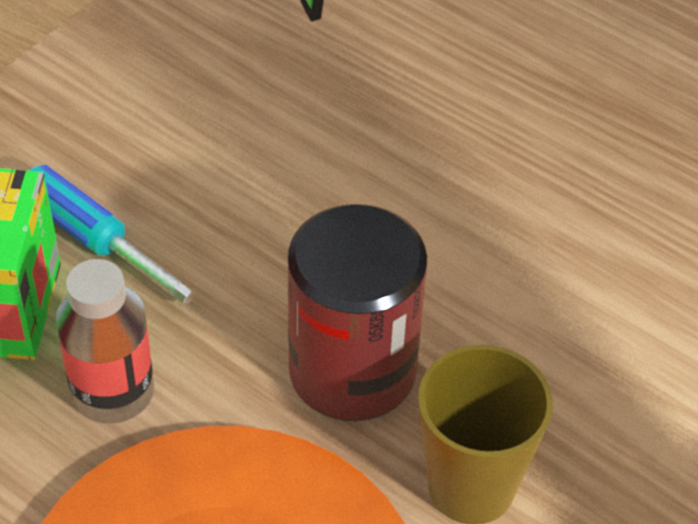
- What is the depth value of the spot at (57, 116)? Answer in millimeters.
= 1066
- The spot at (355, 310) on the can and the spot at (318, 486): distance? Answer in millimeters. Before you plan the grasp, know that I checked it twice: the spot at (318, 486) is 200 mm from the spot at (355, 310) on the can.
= 200
